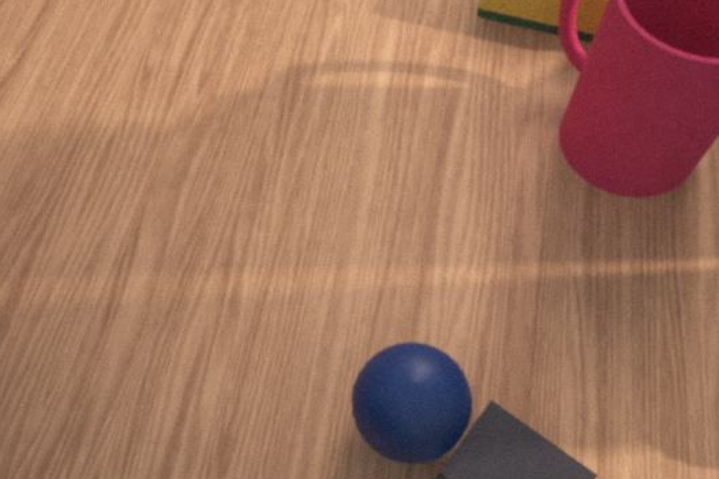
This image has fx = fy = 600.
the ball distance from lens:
25.7 cm
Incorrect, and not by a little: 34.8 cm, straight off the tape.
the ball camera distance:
34.8 cm
